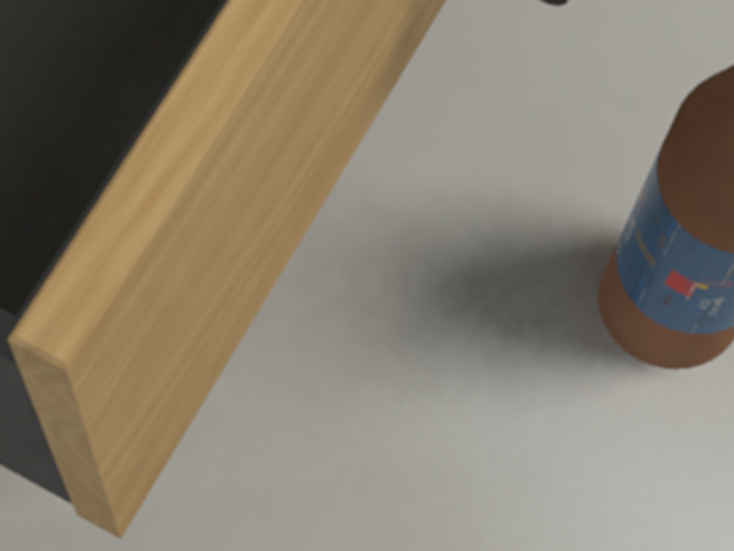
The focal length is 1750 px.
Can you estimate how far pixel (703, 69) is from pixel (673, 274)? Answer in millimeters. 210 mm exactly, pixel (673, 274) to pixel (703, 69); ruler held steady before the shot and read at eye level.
210 mm.
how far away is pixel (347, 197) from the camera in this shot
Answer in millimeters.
970 mm.
